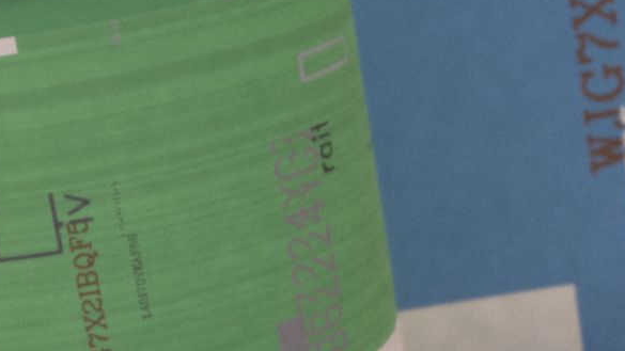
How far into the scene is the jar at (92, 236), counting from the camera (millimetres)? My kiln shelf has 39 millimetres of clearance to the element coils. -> approximately 225 millimetres
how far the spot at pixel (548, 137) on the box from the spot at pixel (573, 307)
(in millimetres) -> approximately 32 millimetres
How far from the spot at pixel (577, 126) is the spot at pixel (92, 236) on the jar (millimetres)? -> approximately 133 millimetres
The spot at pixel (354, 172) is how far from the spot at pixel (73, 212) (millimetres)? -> approximately 43 millimetres
